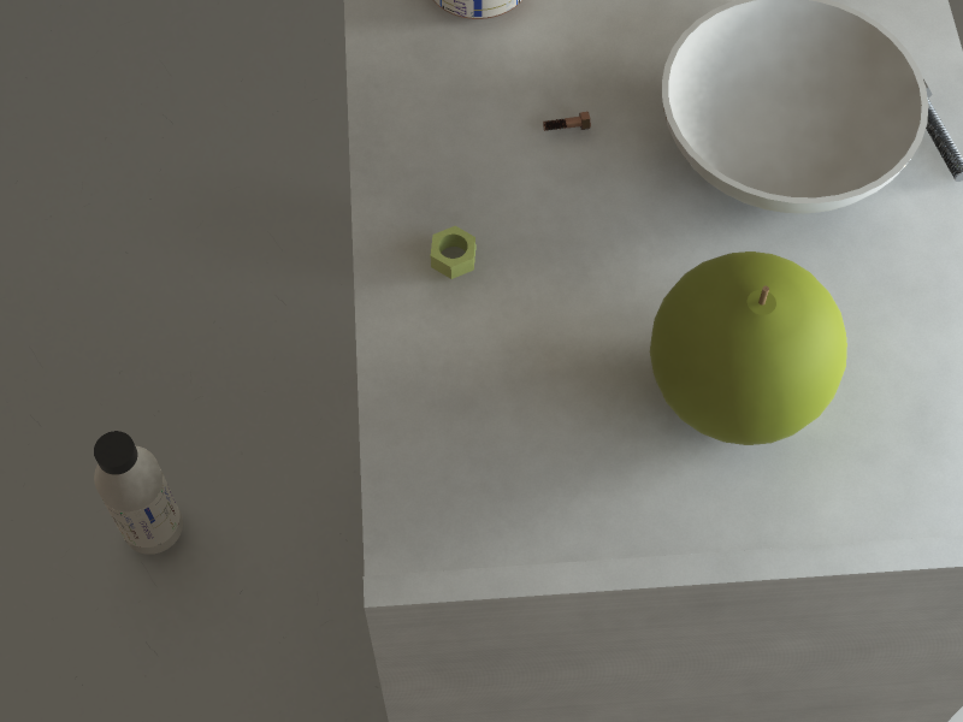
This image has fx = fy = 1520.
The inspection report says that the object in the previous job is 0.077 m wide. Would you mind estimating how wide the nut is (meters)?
0.019 m

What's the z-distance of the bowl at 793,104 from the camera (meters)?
0.721 m

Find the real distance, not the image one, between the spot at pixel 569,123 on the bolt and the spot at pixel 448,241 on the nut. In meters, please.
0.086 m

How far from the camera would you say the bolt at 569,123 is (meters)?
0.714 m

